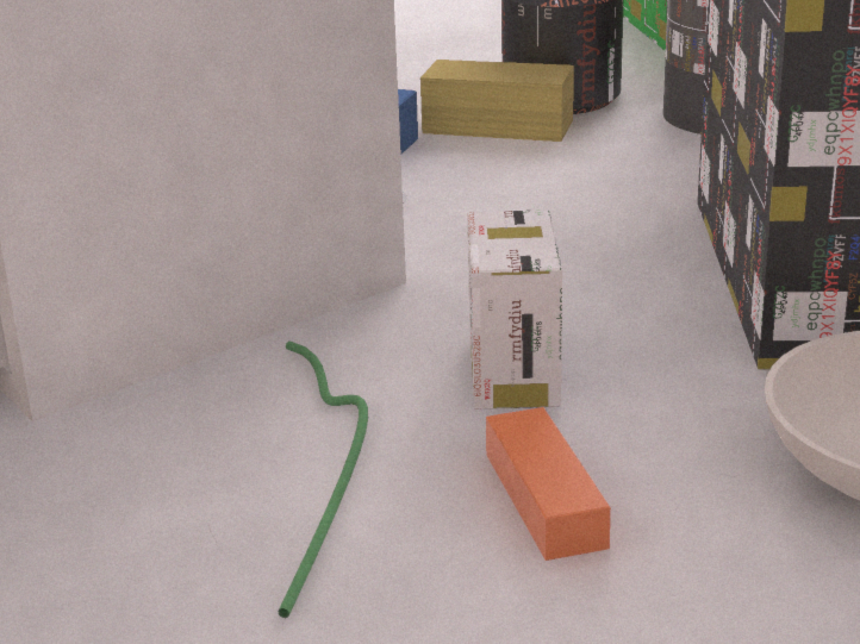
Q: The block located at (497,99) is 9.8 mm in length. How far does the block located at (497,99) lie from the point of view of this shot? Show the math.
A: 9.8 mm can't be right, so I'll go by the picture.
Physical size ≈ 9.8 cm
Endpoints: (421, 97), (572, 103)
Size in the image = √((572 − 421)² + (103 − 97)²) = 151 px
Focal length ≈ 1400 px
Distance = focal length × physical size / size in the image = 1400 × 9.8 / 151 = 90.9 cm
